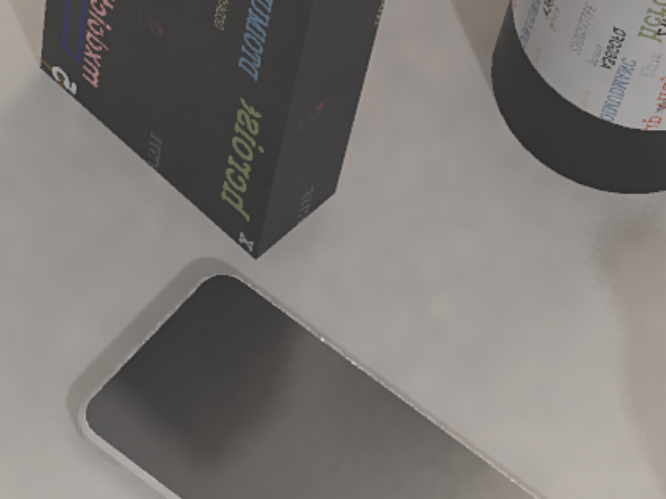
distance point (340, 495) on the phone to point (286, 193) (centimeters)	9.7
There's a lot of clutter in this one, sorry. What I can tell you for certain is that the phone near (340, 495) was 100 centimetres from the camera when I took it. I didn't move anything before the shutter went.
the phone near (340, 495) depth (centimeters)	100
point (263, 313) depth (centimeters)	103.1
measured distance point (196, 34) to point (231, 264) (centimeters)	10.4
